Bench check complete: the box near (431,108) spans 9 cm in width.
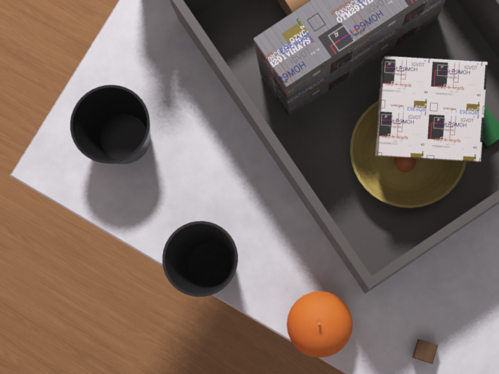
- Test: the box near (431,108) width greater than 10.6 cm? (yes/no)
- No
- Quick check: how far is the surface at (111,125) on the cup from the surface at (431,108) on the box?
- Approximately 31.1 cm
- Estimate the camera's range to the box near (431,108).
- Approximately 86.4 cm
